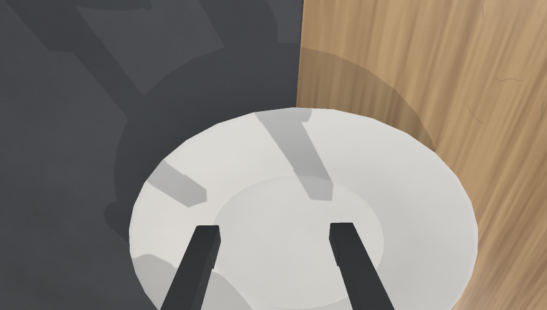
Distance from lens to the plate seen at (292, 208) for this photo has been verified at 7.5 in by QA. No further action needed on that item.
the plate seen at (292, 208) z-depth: 7.5 in
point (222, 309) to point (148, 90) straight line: 8.3 in
